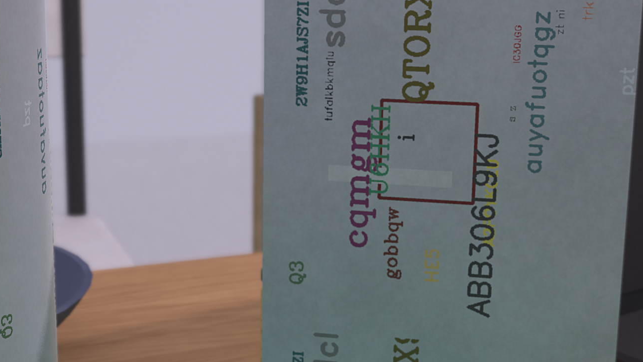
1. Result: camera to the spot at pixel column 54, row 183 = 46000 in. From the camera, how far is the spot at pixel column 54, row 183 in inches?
46000 in can't be right. It looks like about 153.9 in.
